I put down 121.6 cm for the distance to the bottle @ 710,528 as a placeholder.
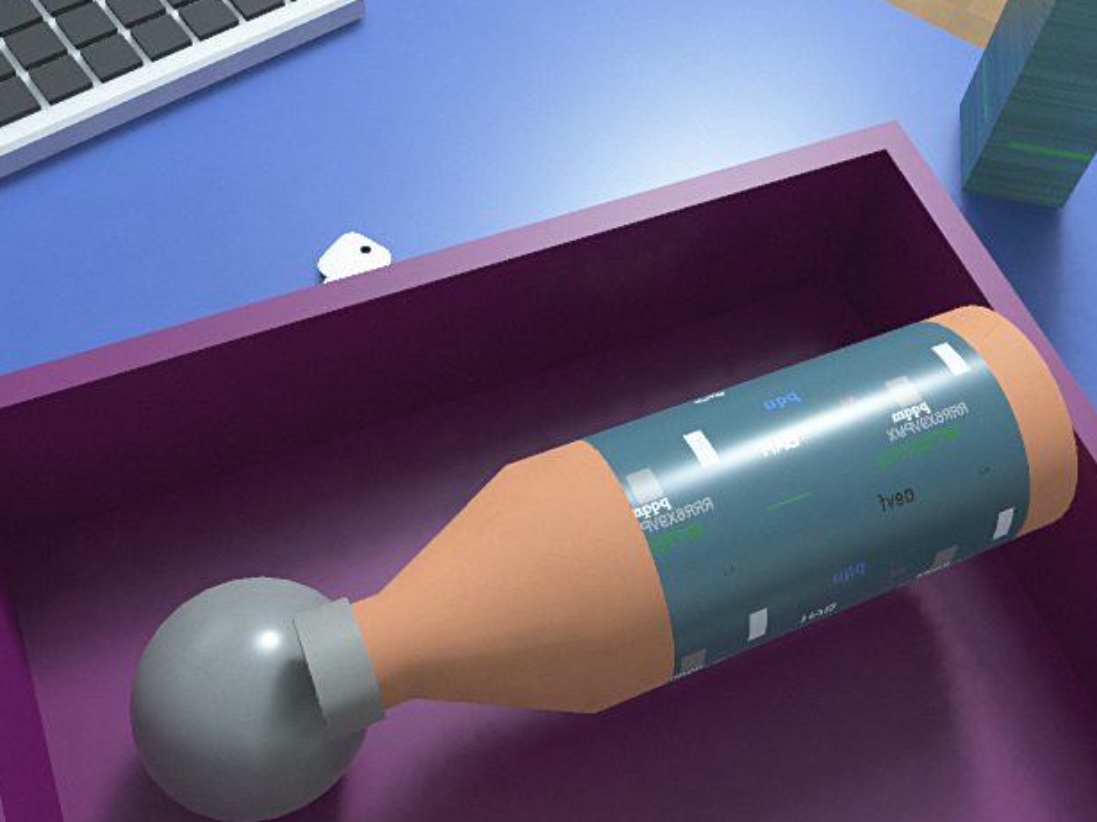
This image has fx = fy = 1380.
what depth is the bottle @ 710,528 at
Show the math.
True span ≈ 6.1 cm
Edge pixels: (644, 418), (728, 657)
Apparent span = sqrt((728 - 644)^2 + (657 - 418)^2) = 253 px
Depth = focal length * true span / apparent span = 1380 * 6.1 / 253 = 33.3 cm
